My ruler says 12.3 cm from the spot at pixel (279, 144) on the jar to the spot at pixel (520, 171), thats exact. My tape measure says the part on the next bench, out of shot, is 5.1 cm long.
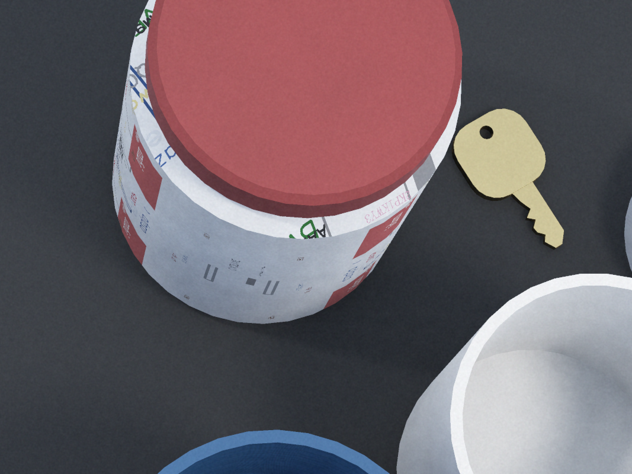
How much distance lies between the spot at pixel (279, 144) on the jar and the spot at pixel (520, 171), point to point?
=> 12.3 cm
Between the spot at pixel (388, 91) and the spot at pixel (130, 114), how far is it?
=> Approx. 5.6 cm
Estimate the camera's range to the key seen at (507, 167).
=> Approx. 57.5 cm
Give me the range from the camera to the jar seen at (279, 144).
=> Approx. 46.6 cm
